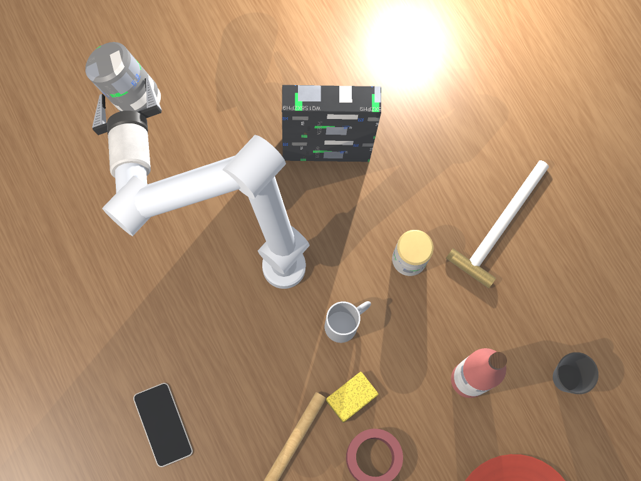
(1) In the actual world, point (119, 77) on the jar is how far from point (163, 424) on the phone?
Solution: Approx. 0.71 meters.
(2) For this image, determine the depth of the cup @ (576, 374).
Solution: Approx. 2.09 meters.
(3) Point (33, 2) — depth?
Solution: Approx. 2.27 meters.
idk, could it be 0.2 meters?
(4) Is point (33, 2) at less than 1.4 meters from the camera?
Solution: No.
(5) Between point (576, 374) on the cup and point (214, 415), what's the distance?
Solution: Approx. 0.75 meters.
